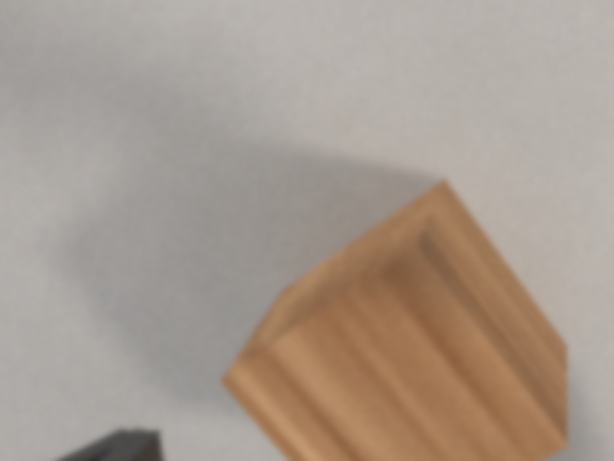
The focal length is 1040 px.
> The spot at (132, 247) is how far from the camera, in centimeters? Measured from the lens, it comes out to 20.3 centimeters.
20.3 cm
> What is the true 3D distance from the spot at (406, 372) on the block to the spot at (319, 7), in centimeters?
about 6.7 cm
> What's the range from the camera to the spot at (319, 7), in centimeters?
about 18 cm
